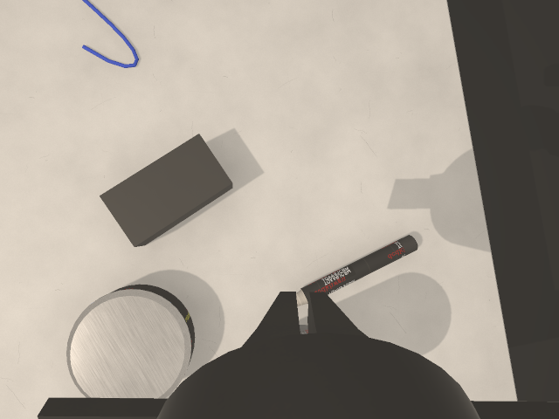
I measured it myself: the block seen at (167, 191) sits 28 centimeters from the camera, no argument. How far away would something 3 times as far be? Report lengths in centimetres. 84 centimeters
